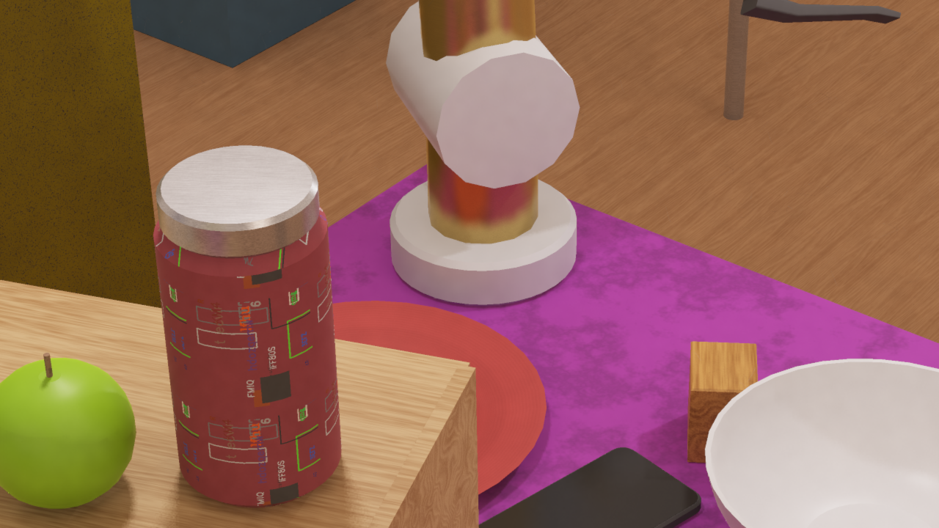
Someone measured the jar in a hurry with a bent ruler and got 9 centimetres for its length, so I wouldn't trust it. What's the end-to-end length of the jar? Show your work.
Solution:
Depth ≈ 85.7 cm
Opposite edges: (234, 146), (259, 506)
Span in pixels = √((259 − 234)² + (506 − 146)²) = 361 px
Focal length ≈ 2210 px
True span = depth × span in pixels ÷ focal length = 85.7 × 361 ÷ 2210 = 14.0 cm
